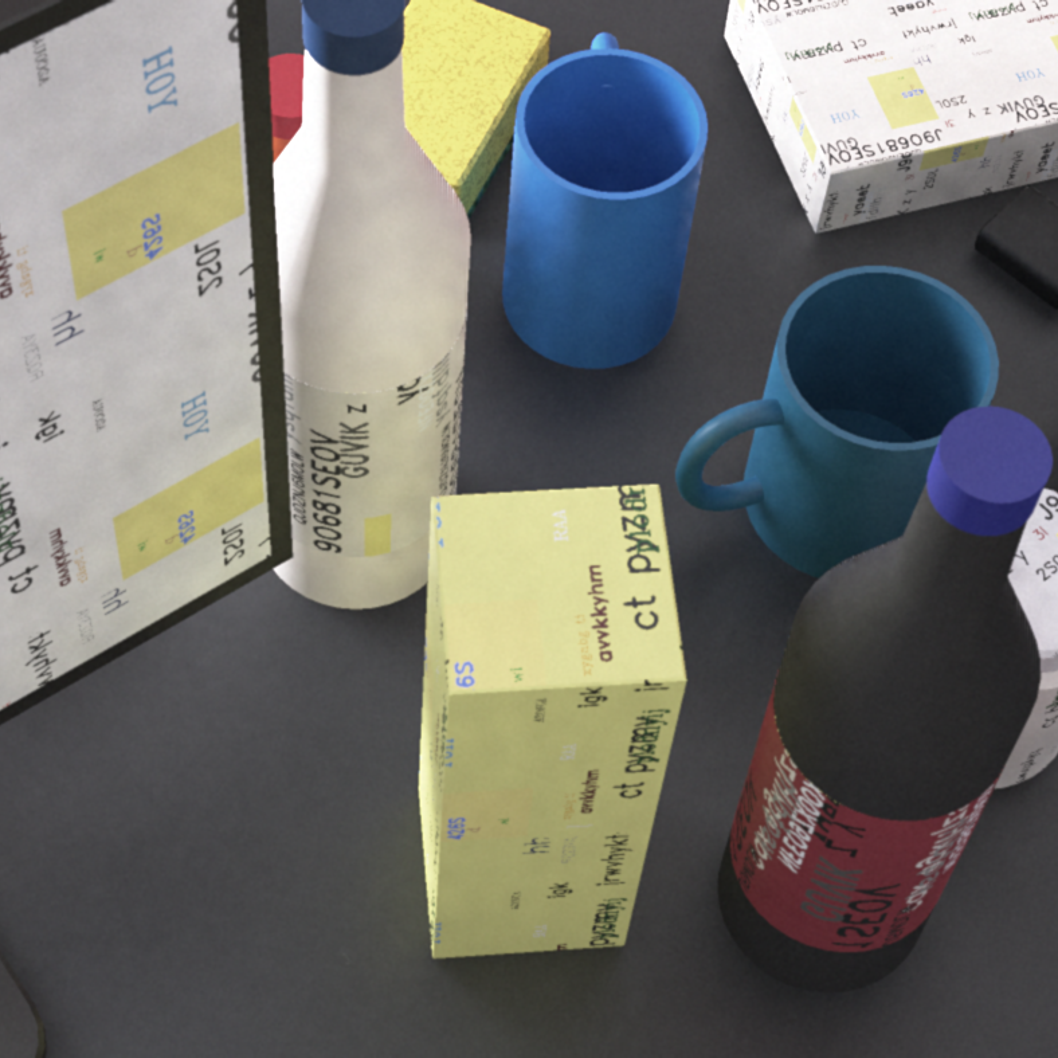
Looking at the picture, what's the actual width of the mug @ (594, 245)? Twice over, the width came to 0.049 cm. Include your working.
0.049 cm can't be right, so I'll go by the picture.
Depth ~ 98.5 cm
Edge pixels: (510, 185), (691, 217)
Span in the image = sqrt((691 - 510)**2 + (217 - 185)**2) = 184 px
Focal length ~ 2590 px
Actual span = depth * span in the image / focal length = 98.5 * 184 / 2590 = 7.0 cm
